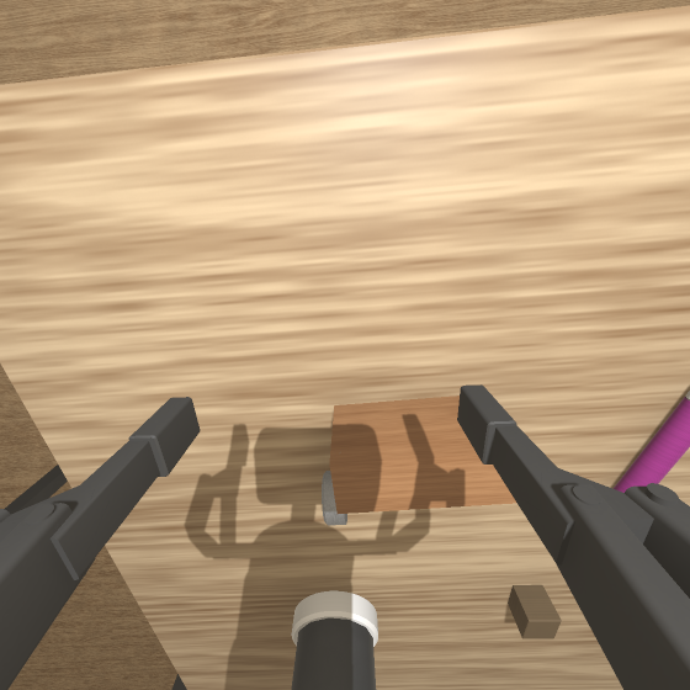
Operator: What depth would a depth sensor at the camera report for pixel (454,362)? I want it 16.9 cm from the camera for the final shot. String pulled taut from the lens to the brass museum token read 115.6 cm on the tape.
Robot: 20.8 cm
